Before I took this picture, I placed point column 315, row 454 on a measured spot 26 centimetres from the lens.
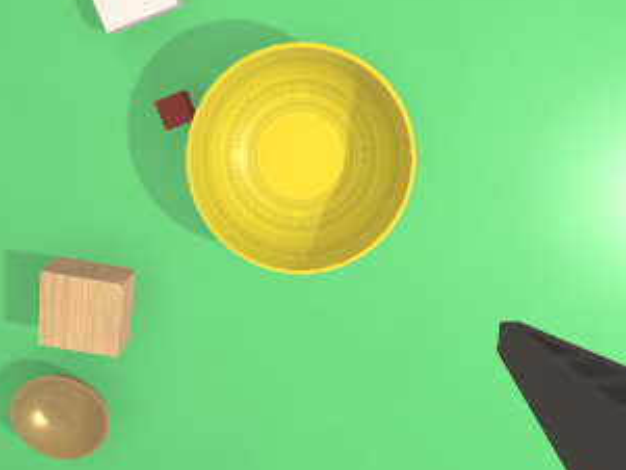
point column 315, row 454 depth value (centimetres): 26
